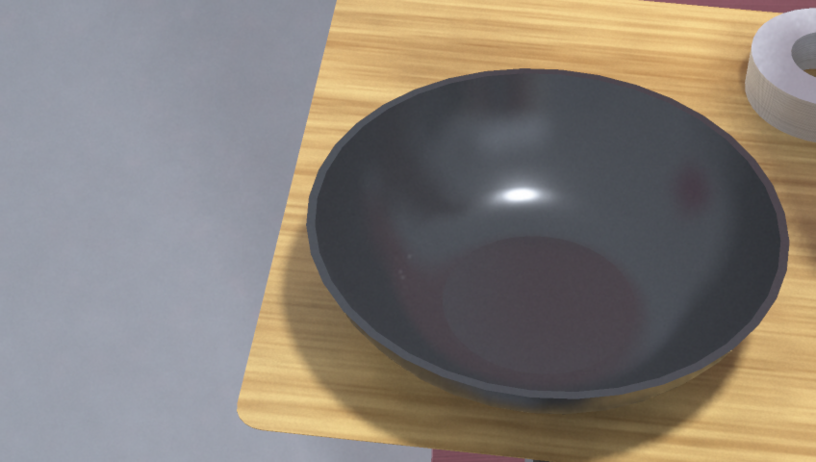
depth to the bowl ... 72.6 centimeters
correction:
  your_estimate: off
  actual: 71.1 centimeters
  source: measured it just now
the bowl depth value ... 71.1 centimeters
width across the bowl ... 15.9 centimeters
